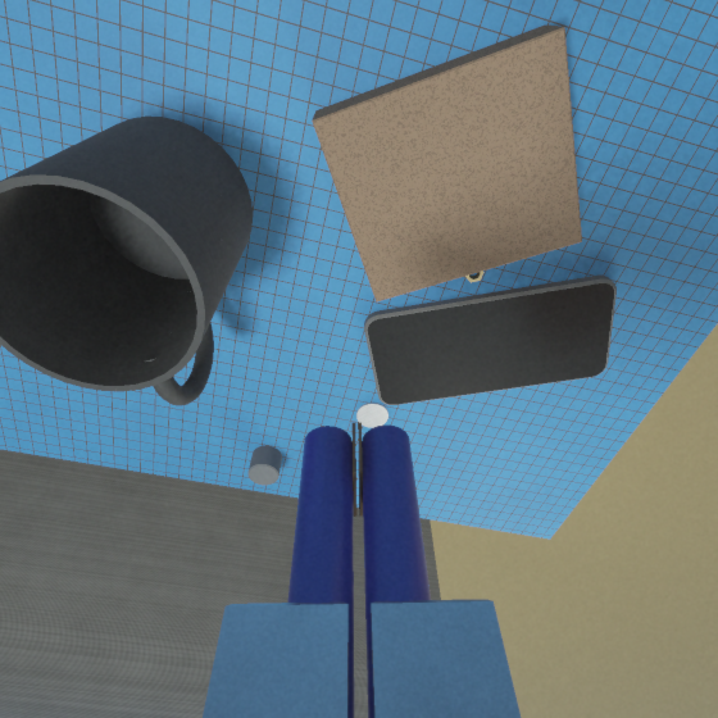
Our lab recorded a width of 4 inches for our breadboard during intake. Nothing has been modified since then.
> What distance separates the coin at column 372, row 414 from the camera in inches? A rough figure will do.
approximately 14 inches
